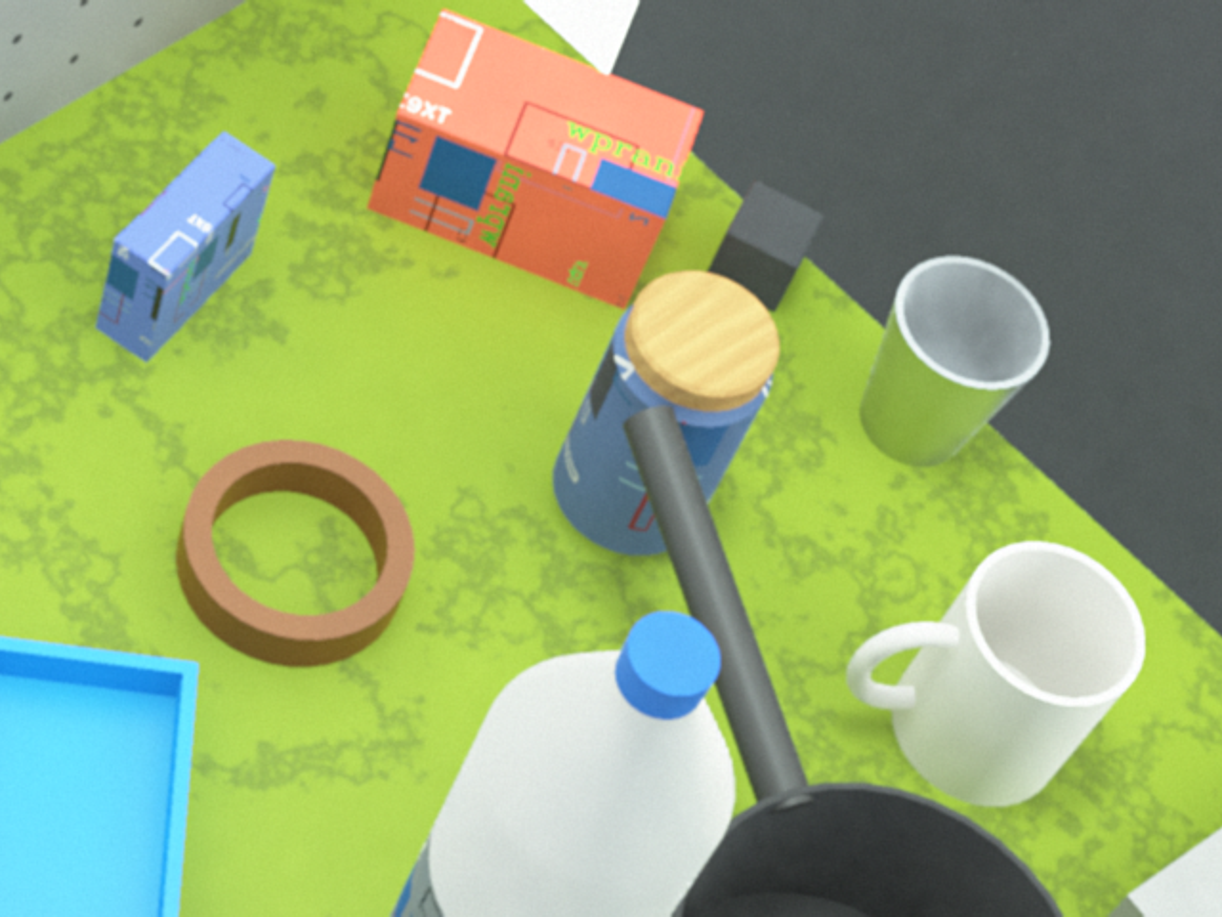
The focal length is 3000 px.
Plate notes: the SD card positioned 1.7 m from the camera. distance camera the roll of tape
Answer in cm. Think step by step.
True size ≈ 9.8 cm
Endpoints: (183, 516), (404, 590)
Apparent size = √((404 − 183)² + (590 − 516)²) = 233 px
Depth = focal length × true size / apparent size = 3000 × 9.8 / 233 = 126.2 cm
